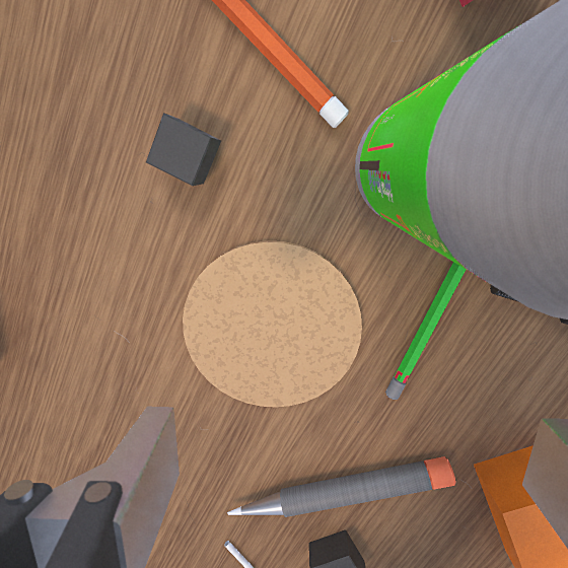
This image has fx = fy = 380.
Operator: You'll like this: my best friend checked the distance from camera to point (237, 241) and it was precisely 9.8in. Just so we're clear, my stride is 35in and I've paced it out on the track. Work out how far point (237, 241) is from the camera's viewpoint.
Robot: 9.8in
